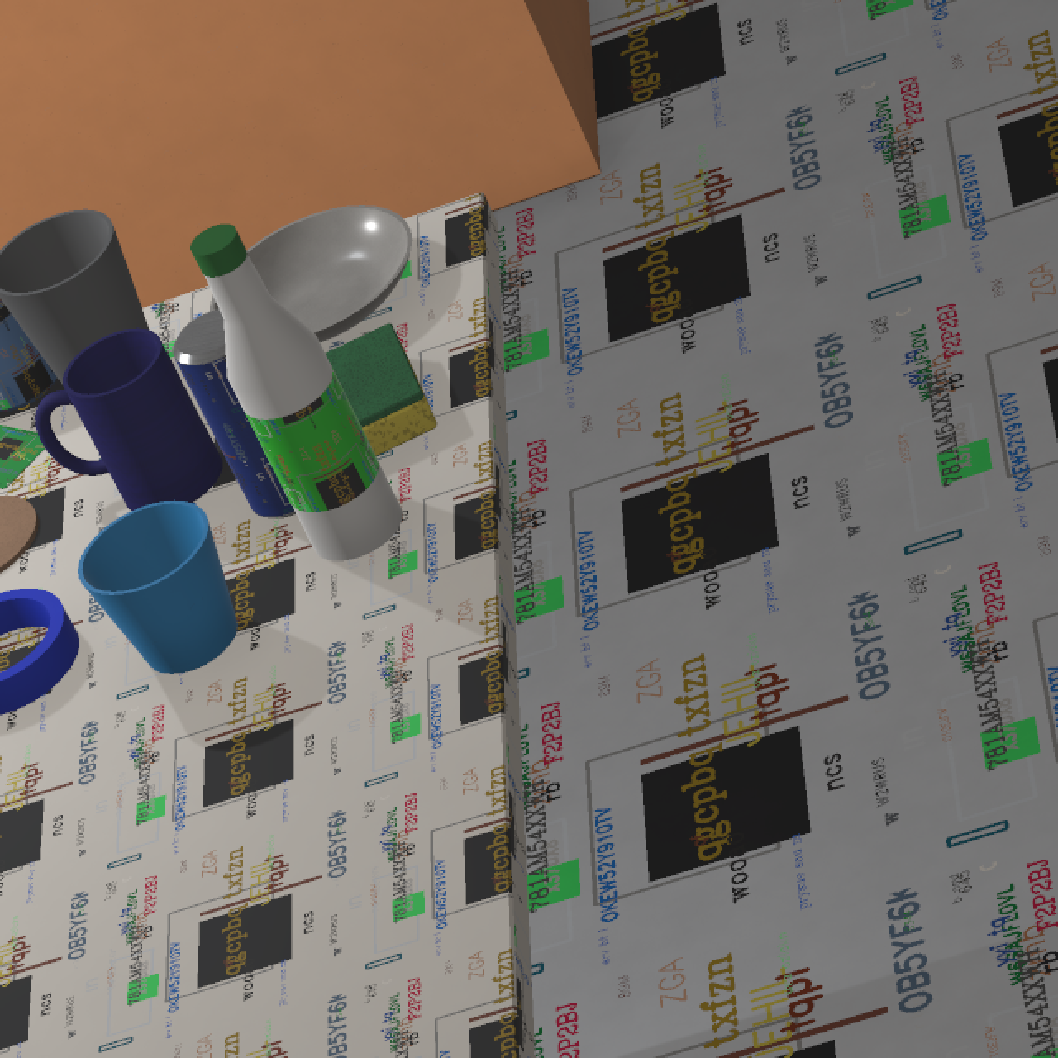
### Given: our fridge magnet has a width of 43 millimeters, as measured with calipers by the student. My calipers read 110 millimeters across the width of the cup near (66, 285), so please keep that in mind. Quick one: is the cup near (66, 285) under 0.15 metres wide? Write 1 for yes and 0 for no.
1

